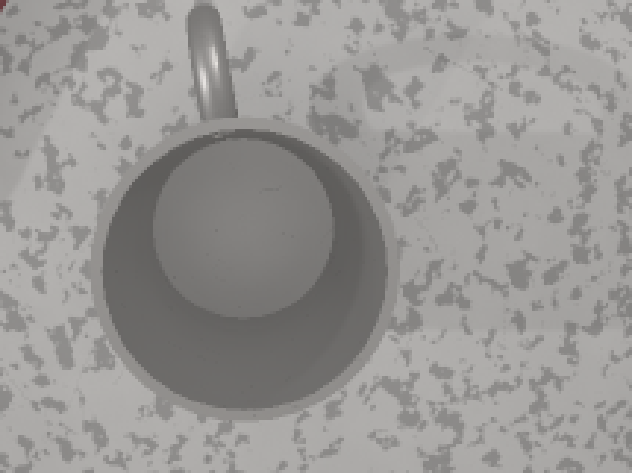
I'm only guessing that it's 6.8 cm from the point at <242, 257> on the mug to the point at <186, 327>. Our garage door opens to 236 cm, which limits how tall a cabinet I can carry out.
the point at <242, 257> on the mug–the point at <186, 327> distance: 4.7 cm
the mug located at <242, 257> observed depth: 27.8 cm
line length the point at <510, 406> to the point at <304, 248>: 11.1 cm
